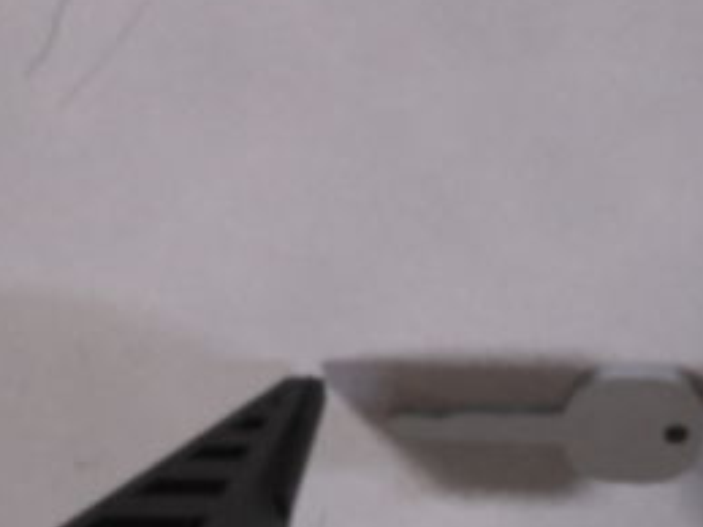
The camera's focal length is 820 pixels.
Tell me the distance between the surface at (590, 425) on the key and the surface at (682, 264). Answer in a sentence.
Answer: I get 3 cm.
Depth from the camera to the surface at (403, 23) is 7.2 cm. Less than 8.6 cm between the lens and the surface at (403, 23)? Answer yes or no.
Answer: yes
